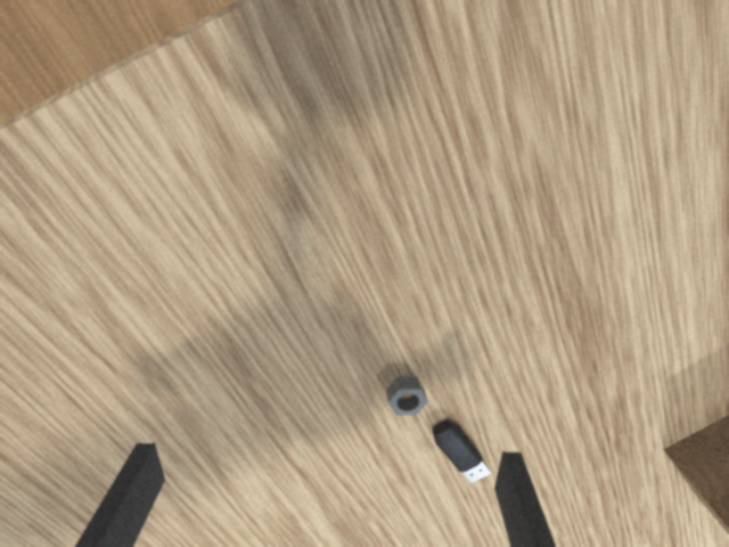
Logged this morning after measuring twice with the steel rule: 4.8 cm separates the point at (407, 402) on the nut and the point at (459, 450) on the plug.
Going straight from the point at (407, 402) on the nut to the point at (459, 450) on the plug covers 4.8 cm.
